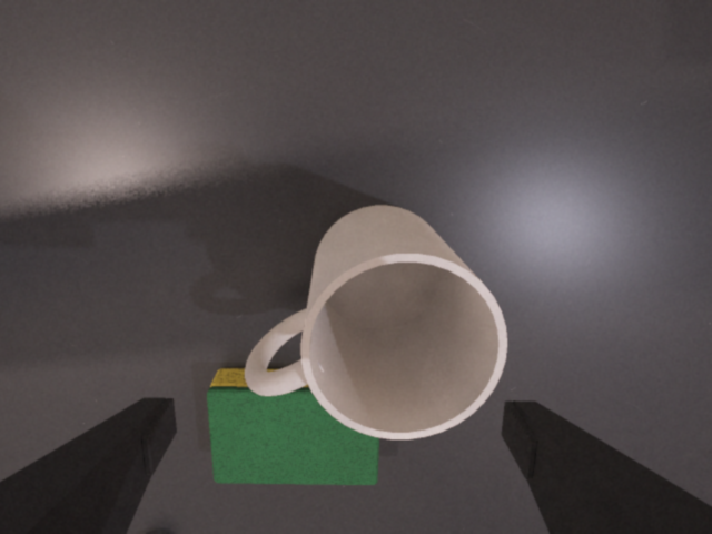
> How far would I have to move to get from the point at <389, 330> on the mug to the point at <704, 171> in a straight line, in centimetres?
18.6 cm
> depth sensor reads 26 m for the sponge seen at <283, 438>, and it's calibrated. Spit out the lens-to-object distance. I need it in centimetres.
That 26 m doesn't fit this picture. I'd estimate 26.2 cm.
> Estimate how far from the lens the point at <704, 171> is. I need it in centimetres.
25.3 cm
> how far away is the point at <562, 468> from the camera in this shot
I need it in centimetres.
10.9 cm
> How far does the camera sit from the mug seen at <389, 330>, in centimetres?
26.5 cm
